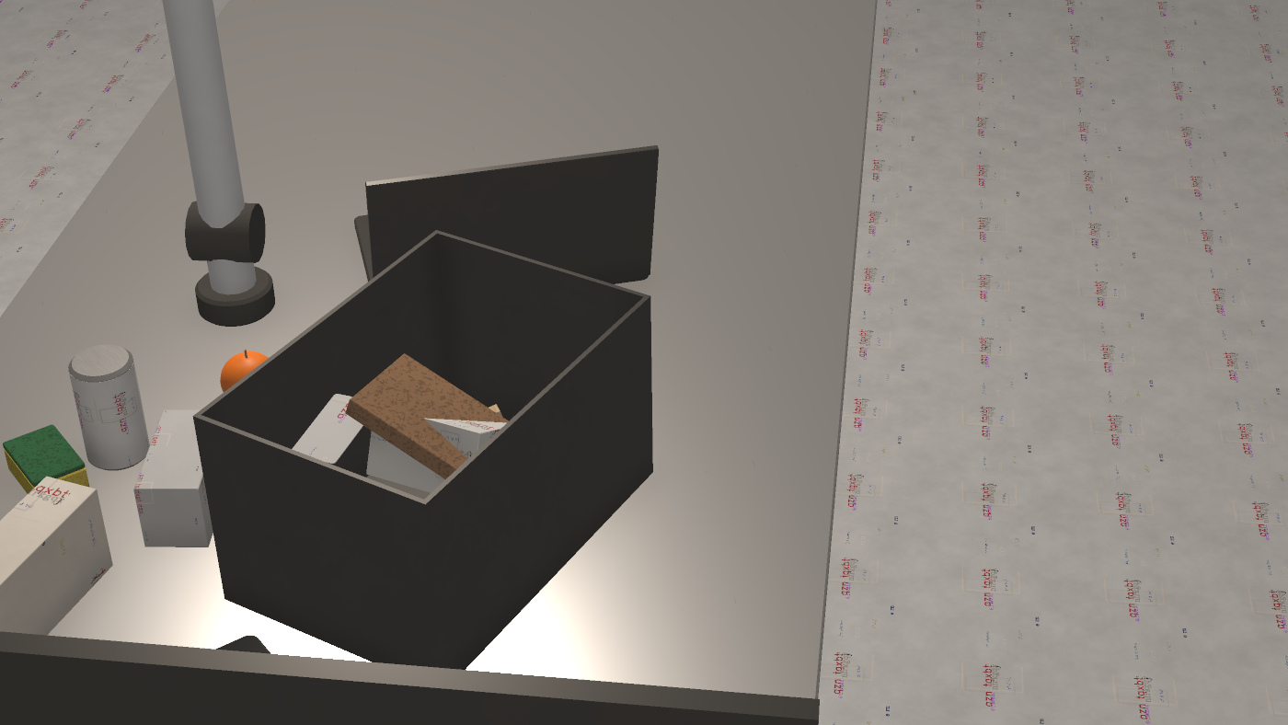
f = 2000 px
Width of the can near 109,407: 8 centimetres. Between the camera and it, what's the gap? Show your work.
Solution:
True size = 8.0 cm, as given
Opposite edges: (78, 413), (141, 401)
Apparent size = √((141 − 78)² + (413 − 401)²) = 64 px
Distance from the camera = focal length × true size ÷ apparent size = 2000 × 8.0 ÷ 64 = 250.0 cm
